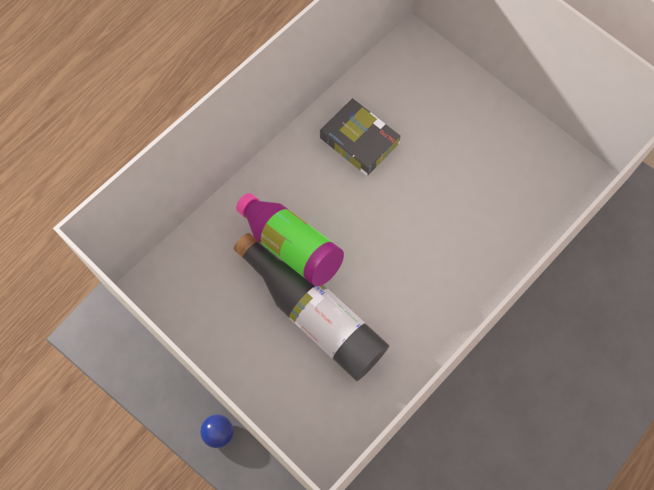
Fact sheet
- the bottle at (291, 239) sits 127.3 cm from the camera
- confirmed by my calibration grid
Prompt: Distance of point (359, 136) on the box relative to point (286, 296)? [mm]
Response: 329

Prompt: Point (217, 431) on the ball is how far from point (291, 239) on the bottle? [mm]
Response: 316

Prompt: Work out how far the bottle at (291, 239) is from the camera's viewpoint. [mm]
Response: 1273

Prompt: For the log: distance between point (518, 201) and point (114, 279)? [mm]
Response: 706

